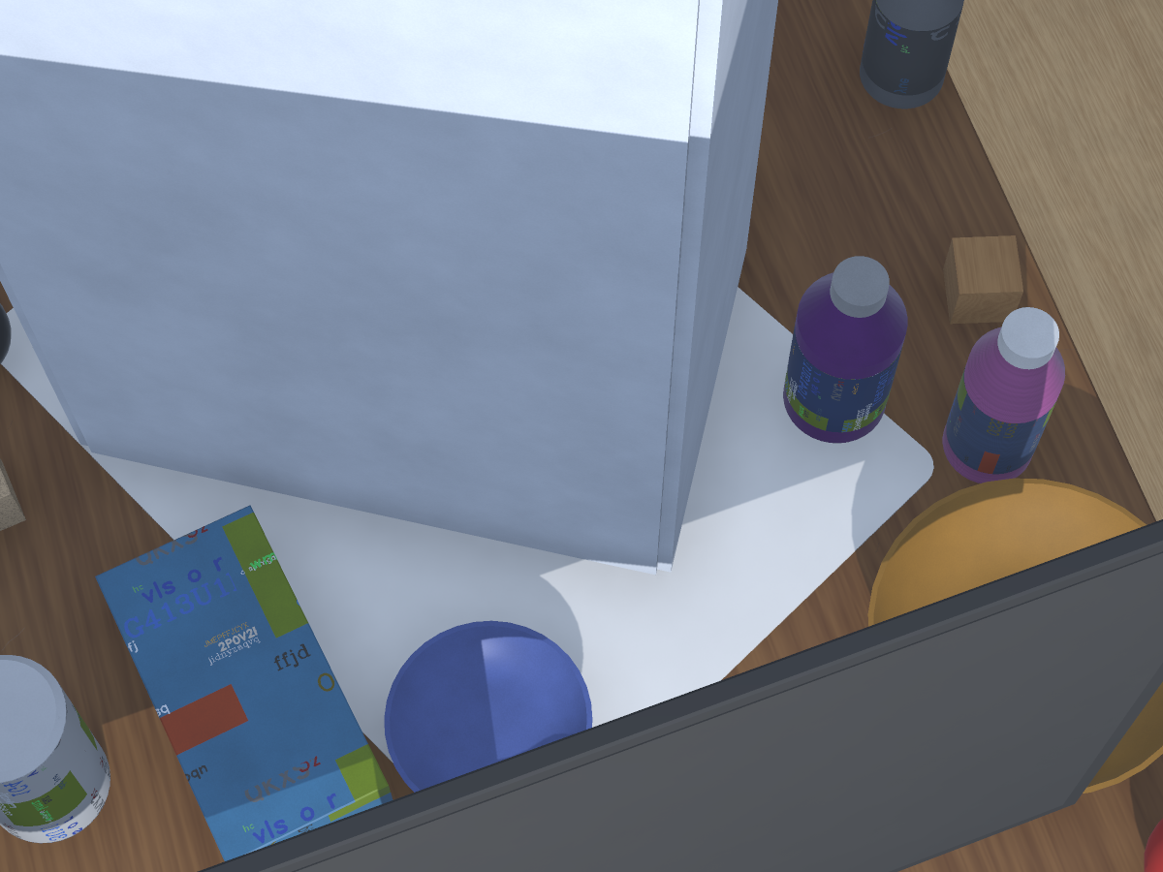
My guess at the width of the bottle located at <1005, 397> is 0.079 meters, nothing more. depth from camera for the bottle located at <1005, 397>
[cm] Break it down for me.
Physical size: about 5.1 cm
Opposite edges: (961, 377), (1050, 412)
Size in the image = sqrt((1050 - 961)^2 + (412 - 377)^2) = 96 px
Focal length: about 2250 px
Depth = focal length * physical size / size in the image = 2250 * 5.1 / 96 = 119.5 cm
